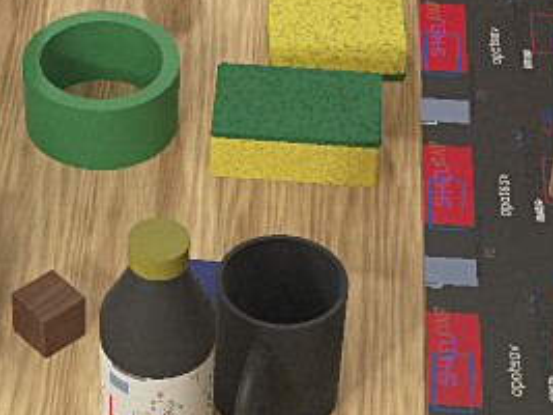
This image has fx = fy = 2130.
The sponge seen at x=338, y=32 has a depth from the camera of 135.5 cm.
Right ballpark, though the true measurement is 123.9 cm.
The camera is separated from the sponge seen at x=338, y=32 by 123.9 cm.
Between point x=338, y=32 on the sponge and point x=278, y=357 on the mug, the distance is 29.2 cm.
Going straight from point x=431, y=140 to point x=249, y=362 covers 130.4 cm.
